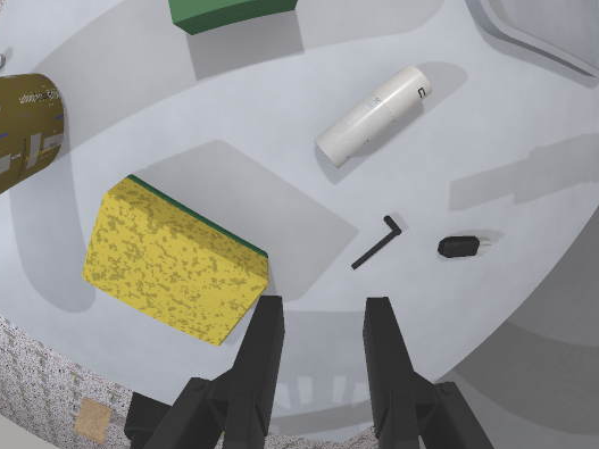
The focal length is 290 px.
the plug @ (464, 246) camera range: 7.7 inches
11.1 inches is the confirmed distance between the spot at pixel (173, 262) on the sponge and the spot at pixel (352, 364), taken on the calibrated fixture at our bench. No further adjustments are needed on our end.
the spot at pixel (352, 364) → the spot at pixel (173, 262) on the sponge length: 11.1 inches
